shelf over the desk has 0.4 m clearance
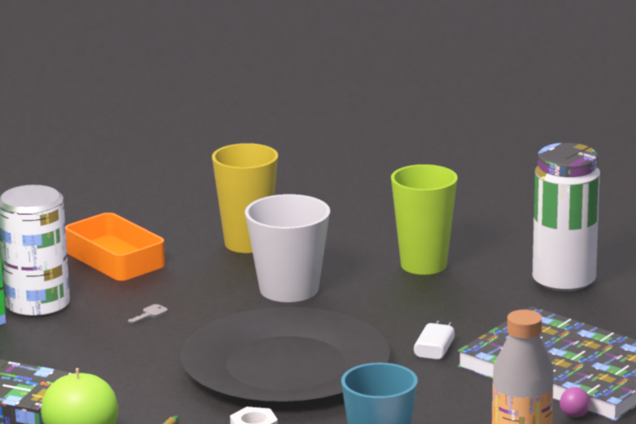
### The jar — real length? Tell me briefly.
About 0.15 m.

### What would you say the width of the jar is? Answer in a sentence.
I'd say 0.06 m.

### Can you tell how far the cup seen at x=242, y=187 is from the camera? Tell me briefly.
Approximately 2.62 m.

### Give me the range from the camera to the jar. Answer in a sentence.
The jar sits about 2.53 m away.

